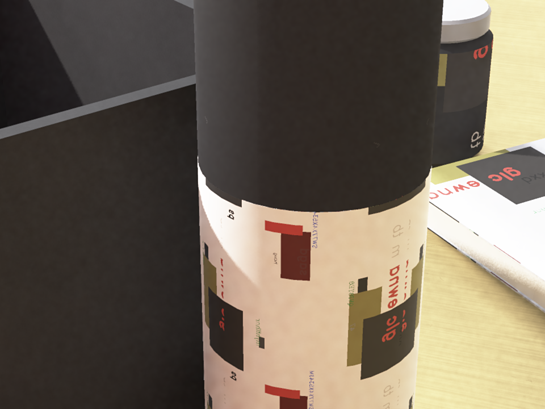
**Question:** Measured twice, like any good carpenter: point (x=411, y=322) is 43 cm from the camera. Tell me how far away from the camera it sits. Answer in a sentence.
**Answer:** The camera is 43 cm from point (x=411, y=322).

